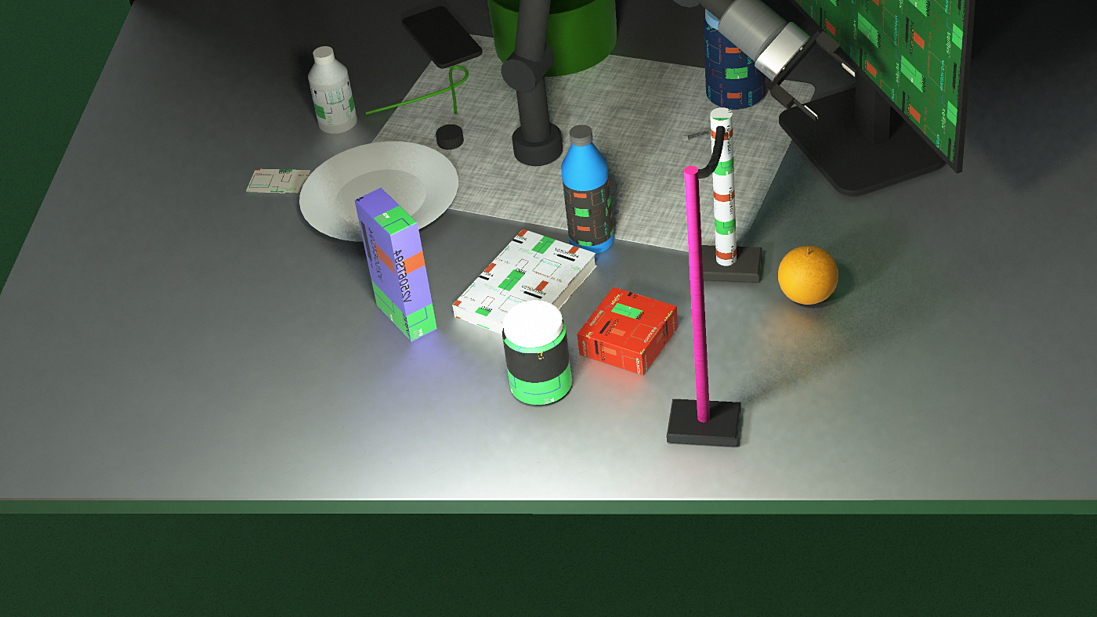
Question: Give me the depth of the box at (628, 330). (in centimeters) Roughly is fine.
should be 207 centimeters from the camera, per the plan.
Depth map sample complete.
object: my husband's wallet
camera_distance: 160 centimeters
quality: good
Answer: 229 centimeters

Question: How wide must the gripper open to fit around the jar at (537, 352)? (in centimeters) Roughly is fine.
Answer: 8 centimeters

